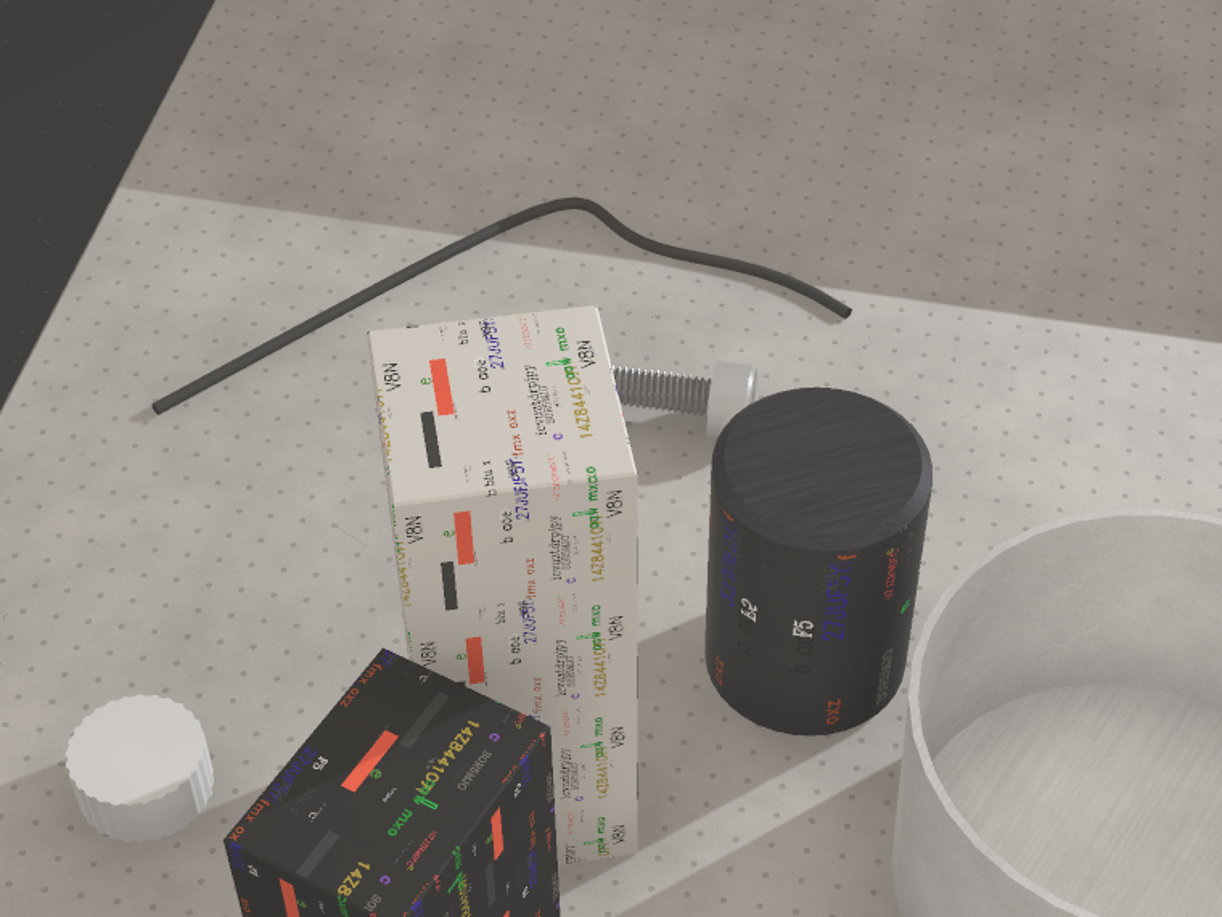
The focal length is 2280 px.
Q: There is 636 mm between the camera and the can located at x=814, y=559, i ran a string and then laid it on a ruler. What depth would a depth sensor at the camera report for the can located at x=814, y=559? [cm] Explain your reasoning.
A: Distance from the camera = 63.6 cm, as given
Answer: 63.6 cm
